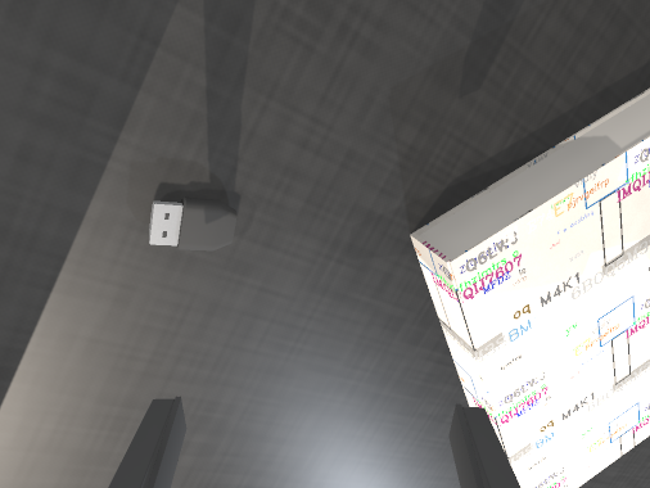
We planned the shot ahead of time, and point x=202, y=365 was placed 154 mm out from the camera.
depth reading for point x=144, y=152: 121 mm
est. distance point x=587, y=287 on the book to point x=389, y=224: 75 mm
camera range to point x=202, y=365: 154 mm
